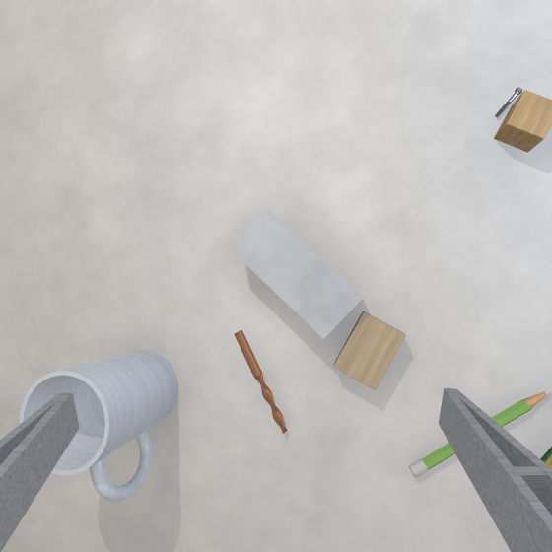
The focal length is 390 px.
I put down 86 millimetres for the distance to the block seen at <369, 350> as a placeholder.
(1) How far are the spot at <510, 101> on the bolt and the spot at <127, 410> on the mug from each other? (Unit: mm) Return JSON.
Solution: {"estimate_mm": 375}
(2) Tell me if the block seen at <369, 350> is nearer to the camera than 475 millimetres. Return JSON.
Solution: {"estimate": true}
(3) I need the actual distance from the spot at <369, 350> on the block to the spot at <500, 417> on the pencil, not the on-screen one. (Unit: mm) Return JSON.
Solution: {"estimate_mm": 110}
